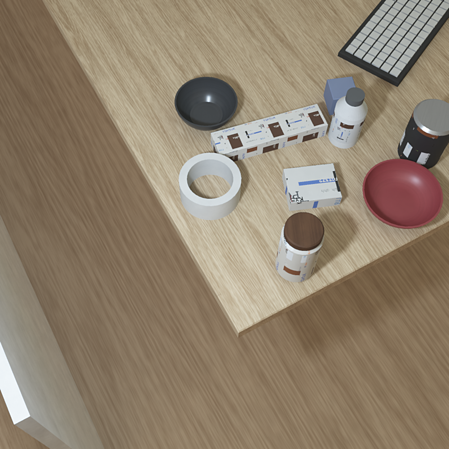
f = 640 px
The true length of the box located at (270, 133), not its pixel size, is 20.3 cm.
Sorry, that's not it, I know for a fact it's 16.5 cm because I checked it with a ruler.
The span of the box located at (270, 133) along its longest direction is 16.5 cm.
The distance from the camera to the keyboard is 100.3 cm.
